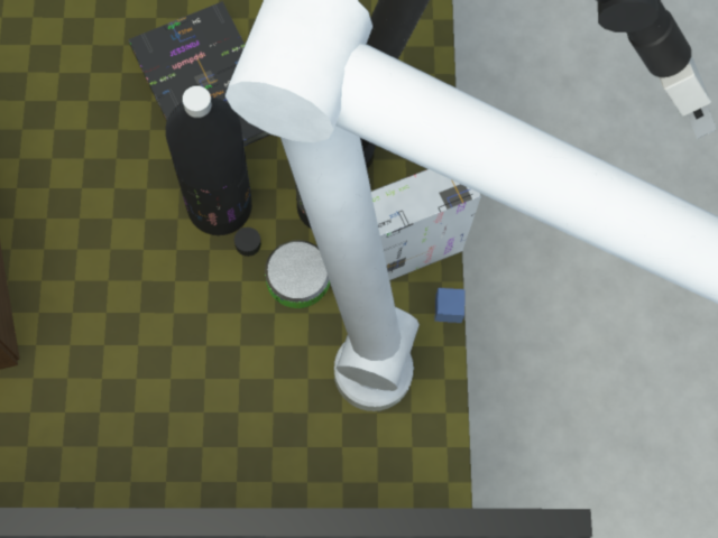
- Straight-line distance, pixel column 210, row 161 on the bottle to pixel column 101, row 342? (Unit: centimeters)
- 31.9 cm
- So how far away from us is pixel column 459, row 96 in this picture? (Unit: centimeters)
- 79.3 cm
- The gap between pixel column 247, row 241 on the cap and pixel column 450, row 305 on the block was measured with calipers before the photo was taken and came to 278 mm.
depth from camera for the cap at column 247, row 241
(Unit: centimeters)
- 152.7 cm
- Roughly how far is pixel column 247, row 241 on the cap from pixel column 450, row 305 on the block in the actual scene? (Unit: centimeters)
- 27.8 cm
